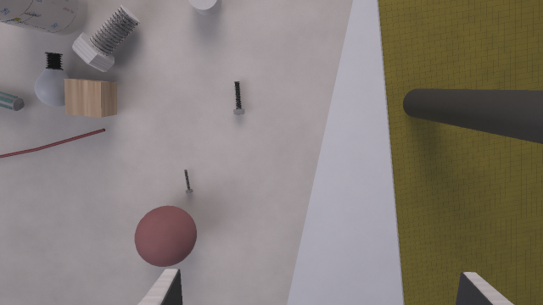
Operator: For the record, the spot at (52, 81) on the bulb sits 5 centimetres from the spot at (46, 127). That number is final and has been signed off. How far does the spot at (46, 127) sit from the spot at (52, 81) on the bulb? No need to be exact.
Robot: 5 centimetres
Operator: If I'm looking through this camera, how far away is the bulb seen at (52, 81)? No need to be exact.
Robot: About 23 centimetres
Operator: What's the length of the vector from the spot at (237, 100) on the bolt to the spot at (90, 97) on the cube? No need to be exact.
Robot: About 11 centimetres
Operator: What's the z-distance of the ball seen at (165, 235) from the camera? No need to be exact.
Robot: About 23 centimetres
